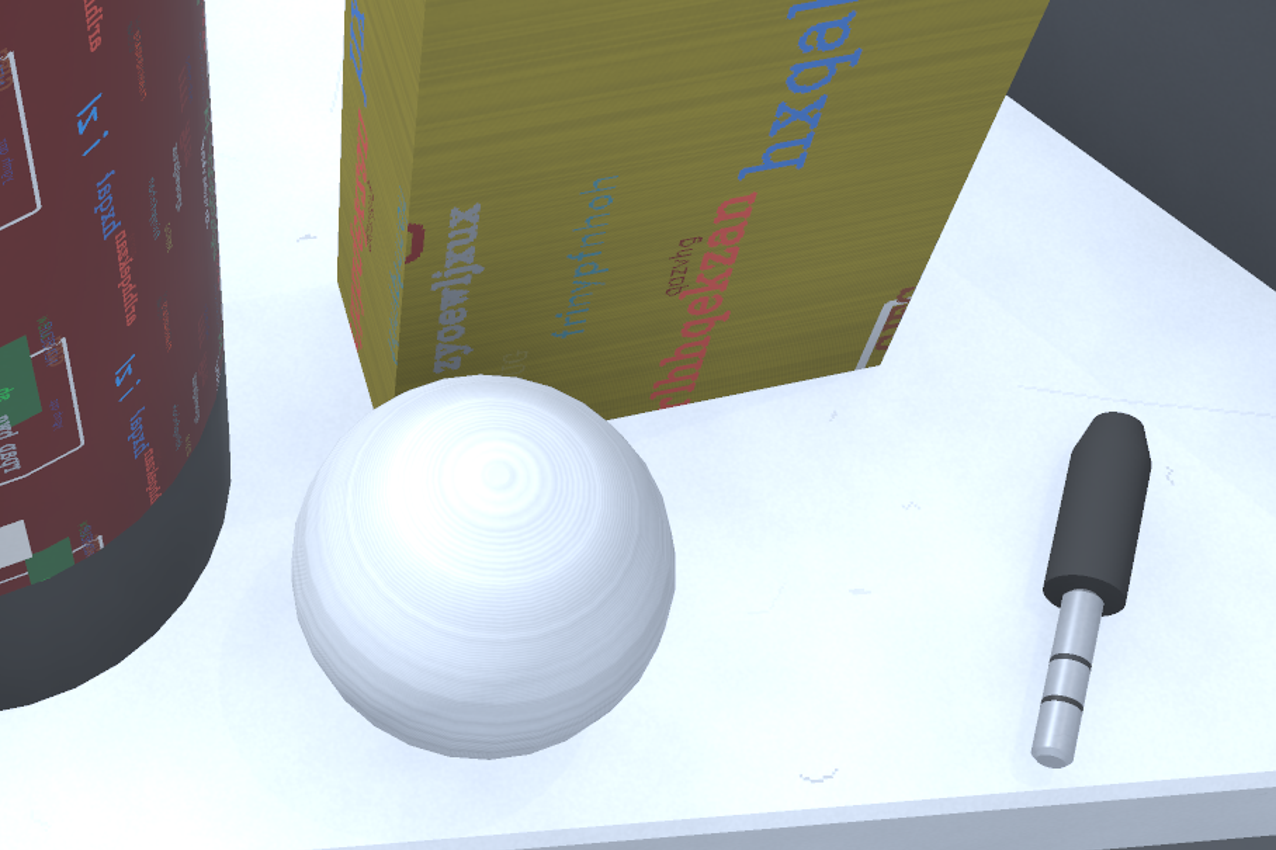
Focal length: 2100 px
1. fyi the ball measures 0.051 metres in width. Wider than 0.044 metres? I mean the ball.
yes
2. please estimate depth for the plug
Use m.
0.313 metres
